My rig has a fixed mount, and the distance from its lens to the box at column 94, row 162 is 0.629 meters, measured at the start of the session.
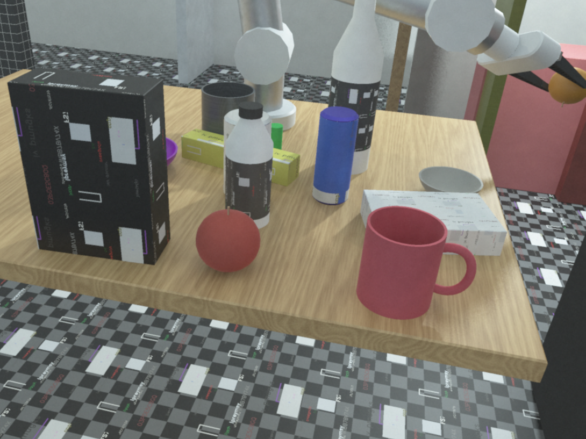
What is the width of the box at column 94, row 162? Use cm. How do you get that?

Distance ≈ 62.9 cm (your figure)
Edges: (23, 169), (167, 163)
Size in pixels = √((167 - 23)² + (169 - 163)²) = 144 px
Focal length ≈ 550 px
Actual size = distance · size in pixels / focal length = 62.9 · 144 / 550 = 16.5 cm
